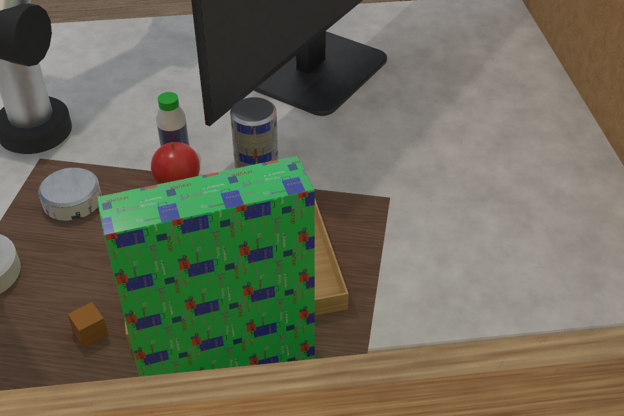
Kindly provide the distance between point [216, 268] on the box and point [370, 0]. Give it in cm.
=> 257.7 cm
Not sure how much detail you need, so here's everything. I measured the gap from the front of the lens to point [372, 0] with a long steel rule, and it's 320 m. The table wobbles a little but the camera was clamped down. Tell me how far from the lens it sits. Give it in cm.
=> About 322.3 cm, going by the photo. Is 320 m a typo?
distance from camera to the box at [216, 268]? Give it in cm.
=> 81.7 cm
